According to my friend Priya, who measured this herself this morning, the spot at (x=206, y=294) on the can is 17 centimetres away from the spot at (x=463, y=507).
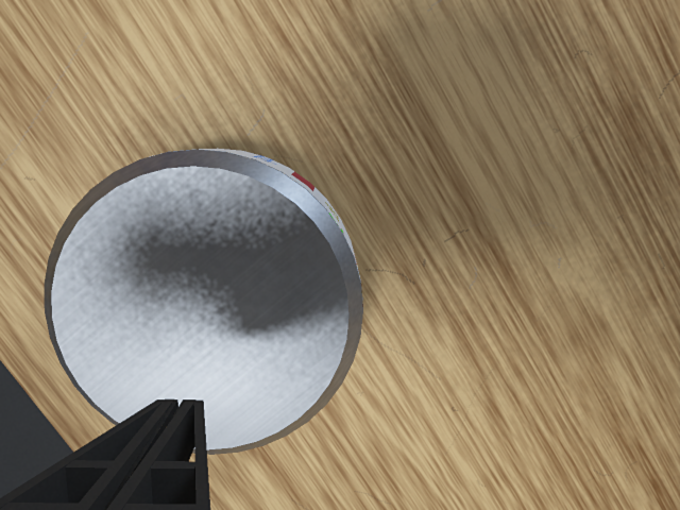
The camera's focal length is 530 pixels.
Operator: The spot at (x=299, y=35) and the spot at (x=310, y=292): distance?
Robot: 10.6 centimetres
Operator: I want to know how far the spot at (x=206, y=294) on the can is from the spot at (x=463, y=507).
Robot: 17 centimetres
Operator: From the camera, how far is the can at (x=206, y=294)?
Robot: 18.7 centimetres
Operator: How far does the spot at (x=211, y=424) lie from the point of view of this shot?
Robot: 19.7 centimetres
